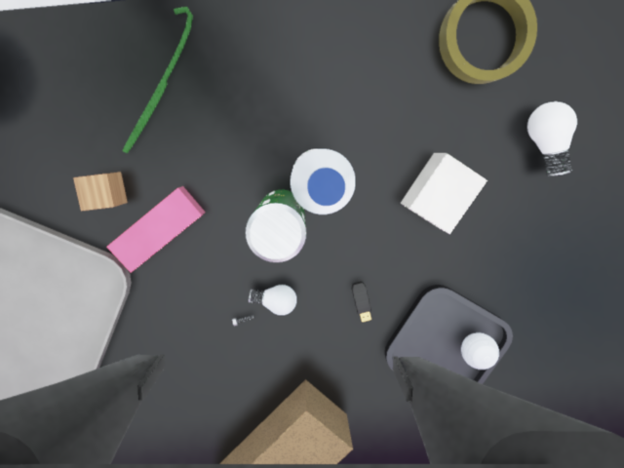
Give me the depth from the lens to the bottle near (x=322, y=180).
~32.6 centimetres

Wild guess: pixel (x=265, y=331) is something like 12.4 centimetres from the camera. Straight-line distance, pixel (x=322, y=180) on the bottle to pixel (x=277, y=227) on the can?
~6.6 centimetres

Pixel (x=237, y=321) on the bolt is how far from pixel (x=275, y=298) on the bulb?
~6.7 centimetres

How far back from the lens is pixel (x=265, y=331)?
~52.9 centimetres

